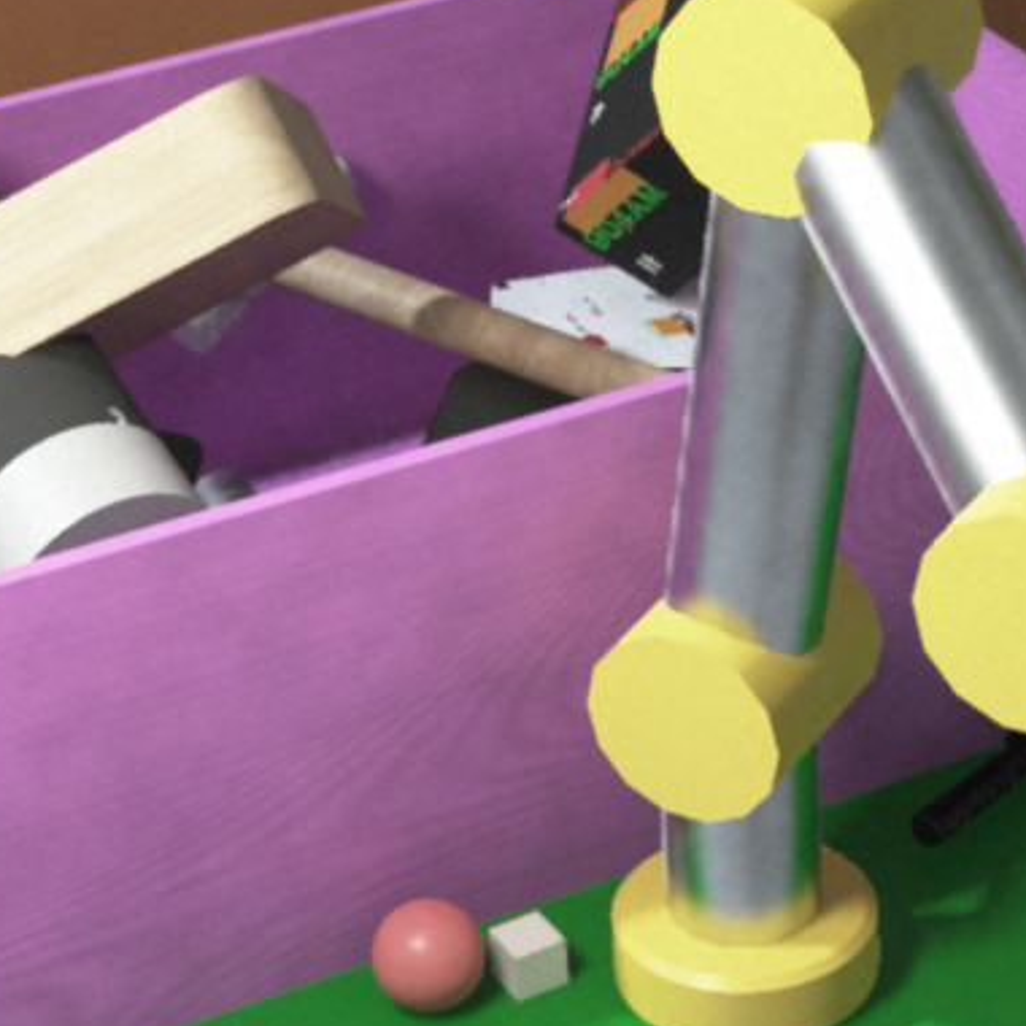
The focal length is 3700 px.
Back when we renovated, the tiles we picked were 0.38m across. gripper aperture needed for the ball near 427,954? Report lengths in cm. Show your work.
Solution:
Depth ≈ 144.0 cm
Opposite edges: (373, 955), (484, 955)
Apparent size = 484 - 373 = 111 px
True size = depth * apparent size / focal length = 144.0 * 111 / 3700 = 4.3 cm
